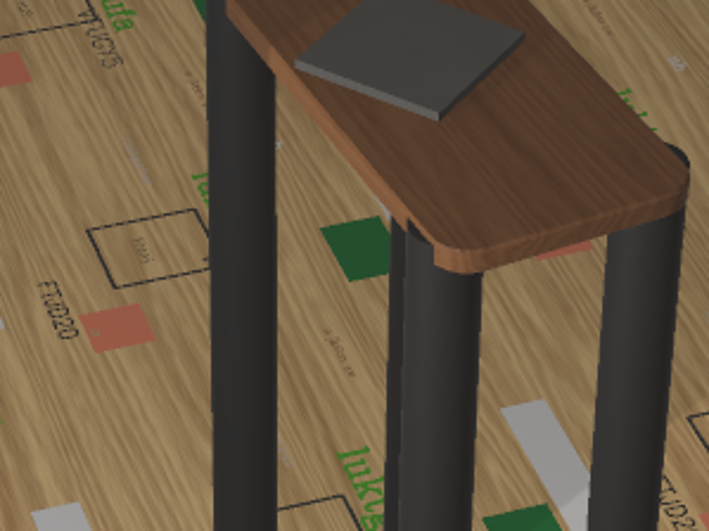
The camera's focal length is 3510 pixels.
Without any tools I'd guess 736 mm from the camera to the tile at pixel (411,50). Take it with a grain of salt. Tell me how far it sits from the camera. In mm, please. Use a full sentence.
The range from the camera to the tile at pixel (411,50) is 1004mm.
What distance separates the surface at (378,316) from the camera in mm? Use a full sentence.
The camera sees the surface at (378,316) at a depth of 1352mm.
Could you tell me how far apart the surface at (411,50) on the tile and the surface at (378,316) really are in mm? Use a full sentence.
Between the surface at (411,50) on the tile and the surface at (378,316), the distance is 357mm.
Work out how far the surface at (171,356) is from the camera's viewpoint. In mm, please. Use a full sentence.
Relative to the camera, the surface at (171,356) sits at a depth of 1331mm.
